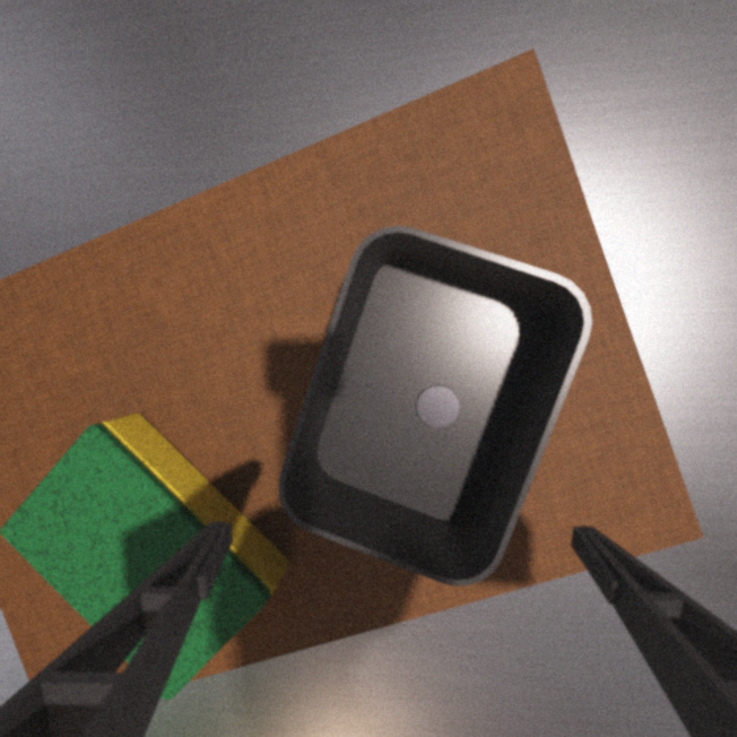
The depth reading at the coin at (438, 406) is 8.5 inches.
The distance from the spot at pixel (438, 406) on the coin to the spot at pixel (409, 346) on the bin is 1.2 inches.
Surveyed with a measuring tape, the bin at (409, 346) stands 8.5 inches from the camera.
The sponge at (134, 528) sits 8 inches from the camera.
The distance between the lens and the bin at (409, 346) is 8.5 inches.
